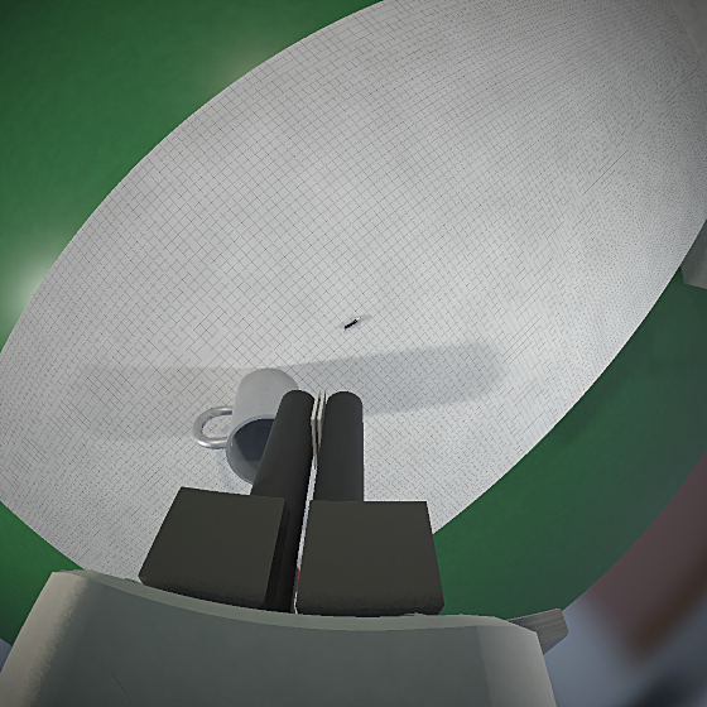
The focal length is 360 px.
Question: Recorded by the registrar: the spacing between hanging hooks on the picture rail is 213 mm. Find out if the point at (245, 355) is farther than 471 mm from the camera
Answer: no

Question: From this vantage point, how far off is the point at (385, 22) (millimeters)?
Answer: 271 mm

